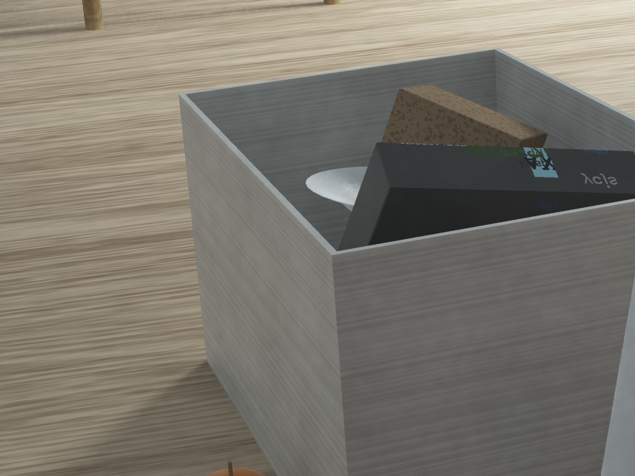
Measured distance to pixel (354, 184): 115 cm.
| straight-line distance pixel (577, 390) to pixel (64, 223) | 80.4 cm |
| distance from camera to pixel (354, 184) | 115 cm |
